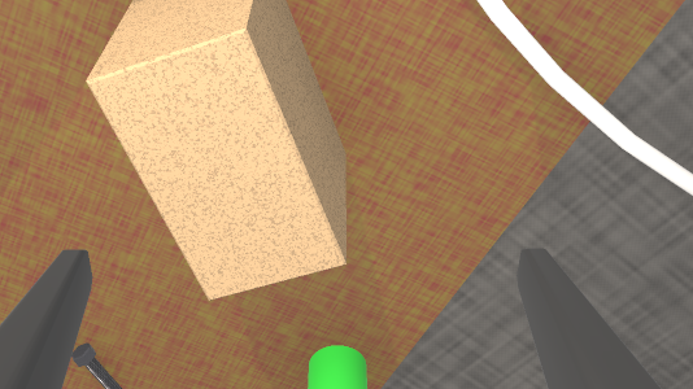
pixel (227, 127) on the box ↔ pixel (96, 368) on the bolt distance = 19.3 cm
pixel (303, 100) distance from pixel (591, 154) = 12.5 cm
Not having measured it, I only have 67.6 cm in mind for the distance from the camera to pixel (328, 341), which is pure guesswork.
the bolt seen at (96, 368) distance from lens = 37.9 cm
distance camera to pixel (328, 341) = 37.9 cm
